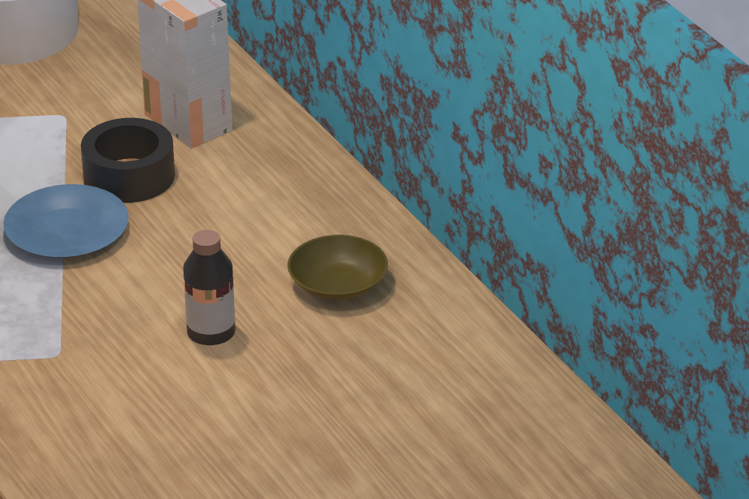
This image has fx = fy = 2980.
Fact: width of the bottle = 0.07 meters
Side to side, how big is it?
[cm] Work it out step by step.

Actual size ≈ 7.0 cm (given)
Answer: 7.0 cm
